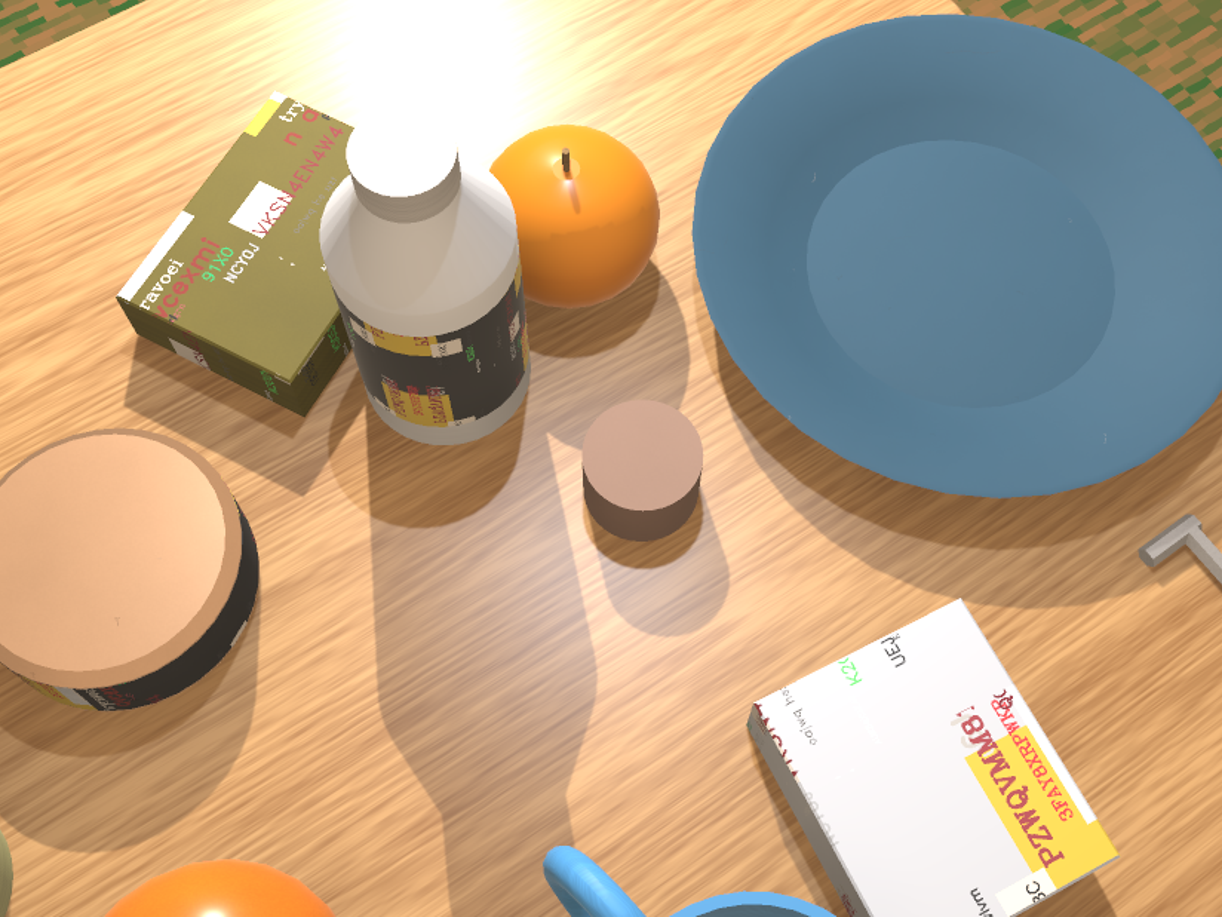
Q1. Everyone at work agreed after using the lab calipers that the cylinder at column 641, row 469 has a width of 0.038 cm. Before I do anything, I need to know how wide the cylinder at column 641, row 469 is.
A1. About 0.038 m, going by the photo. Is 0.038 cm a typo?

